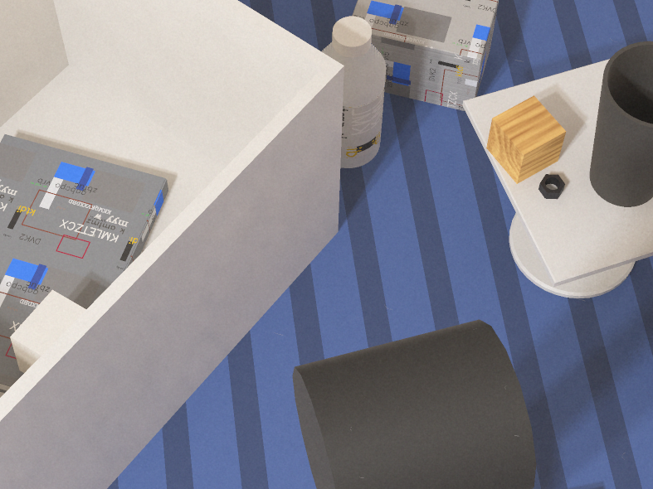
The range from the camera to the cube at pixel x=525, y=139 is 989mm.
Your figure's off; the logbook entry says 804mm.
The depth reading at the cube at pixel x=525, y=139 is 804mm.
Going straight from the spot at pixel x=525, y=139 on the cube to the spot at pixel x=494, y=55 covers 211mm.
